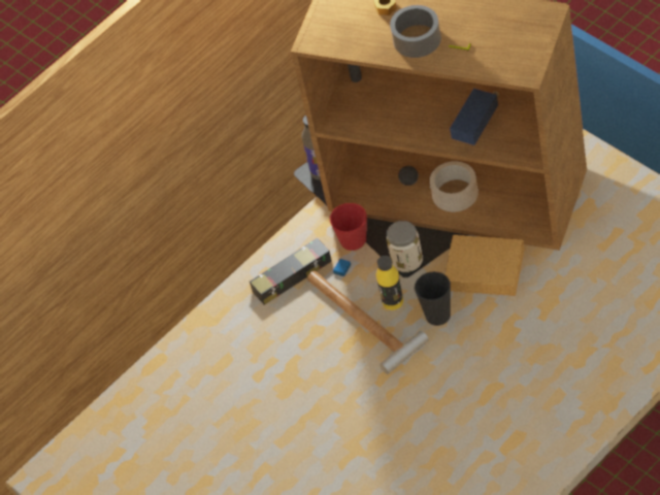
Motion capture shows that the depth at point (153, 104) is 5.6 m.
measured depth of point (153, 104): 5.6 m
